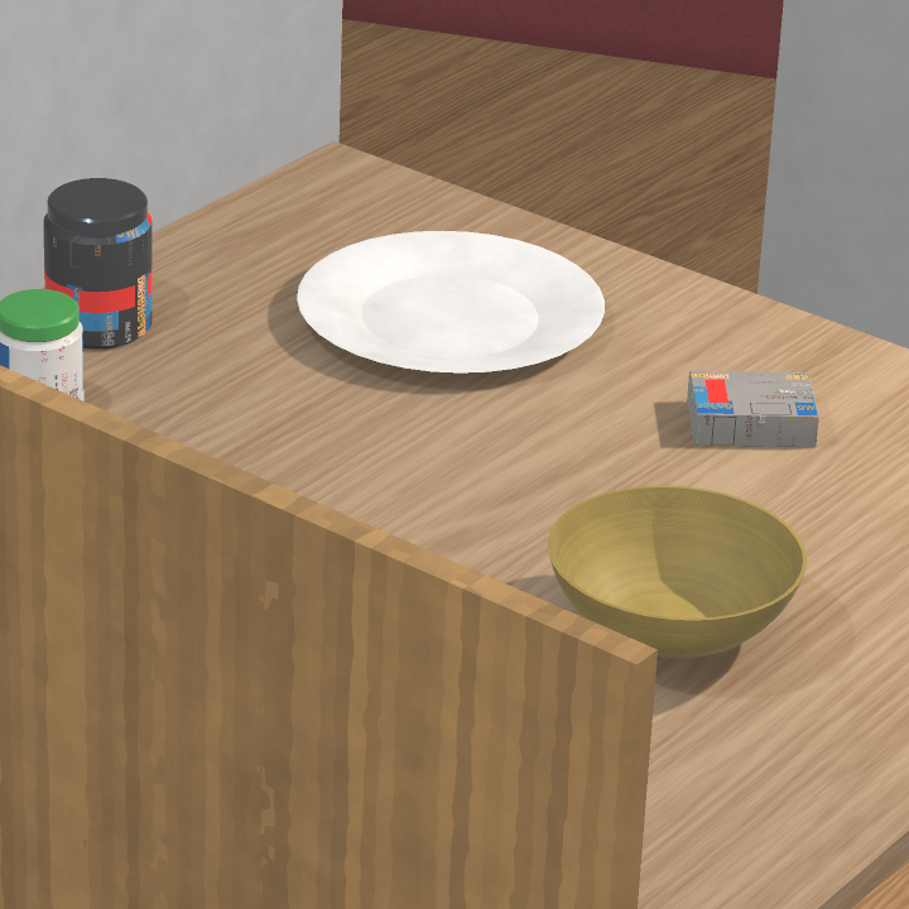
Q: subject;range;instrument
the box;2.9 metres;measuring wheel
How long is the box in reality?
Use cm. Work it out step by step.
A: Depth = 290.0 cm (your figure)
Opposite edges: (688, 409), (816, 409)
Apparent size = 816 - 688 = 128 px
Focal length ≈ 3630 px
True size = depth * apparent size / focal length = 290.0 * 128 / 3630 = 10.2 cm
